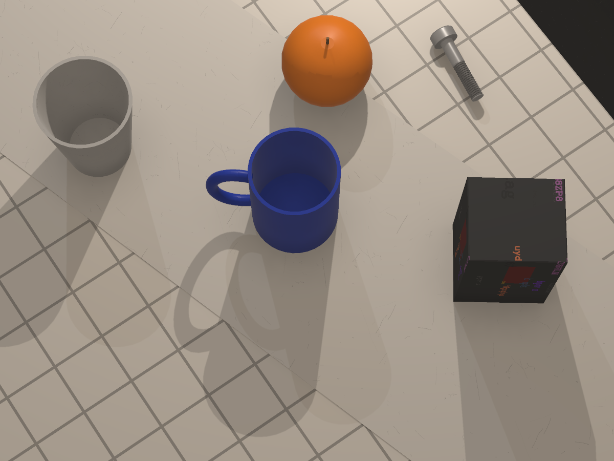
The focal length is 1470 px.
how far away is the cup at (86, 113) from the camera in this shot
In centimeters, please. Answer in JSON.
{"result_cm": 128.7}
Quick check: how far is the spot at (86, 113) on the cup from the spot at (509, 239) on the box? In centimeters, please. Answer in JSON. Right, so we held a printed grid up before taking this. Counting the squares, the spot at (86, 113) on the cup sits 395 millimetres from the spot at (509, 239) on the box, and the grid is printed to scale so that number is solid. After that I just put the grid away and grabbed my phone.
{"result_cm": 39.5}
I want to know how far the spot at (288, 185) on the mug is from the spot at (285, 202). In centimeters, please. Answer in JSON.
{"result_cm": 1.5}
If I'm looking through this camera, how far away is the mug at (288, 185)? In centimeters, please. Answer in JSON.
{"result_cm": 127.9}
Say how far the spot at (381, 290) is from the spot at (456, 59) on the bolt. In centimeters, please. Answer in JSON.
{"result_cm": 21.9}
